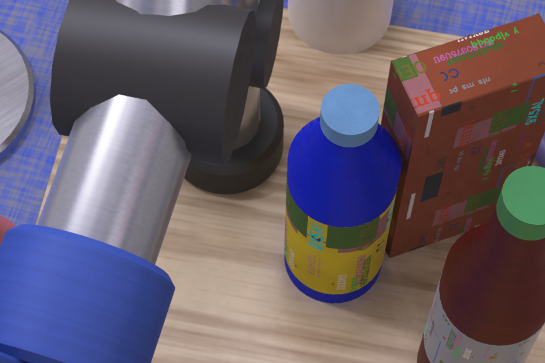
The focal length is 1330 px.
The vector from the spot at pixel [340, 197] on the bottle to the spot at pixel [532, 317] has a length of 11.8 cm.
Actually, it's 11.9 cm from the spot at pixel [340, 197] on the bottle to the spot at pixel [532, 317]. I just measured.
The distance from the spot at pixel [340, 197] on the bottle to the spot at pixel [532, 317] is 11.9 cm.
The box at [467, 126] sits 71.9 cm from the camera.
